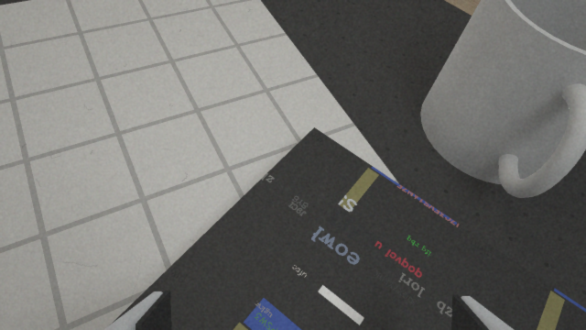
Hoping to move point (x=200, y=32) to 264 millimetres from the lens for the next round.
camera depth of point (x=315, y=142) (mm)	227
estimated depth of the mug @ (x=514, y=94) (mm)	202
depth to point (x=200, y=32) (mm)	297
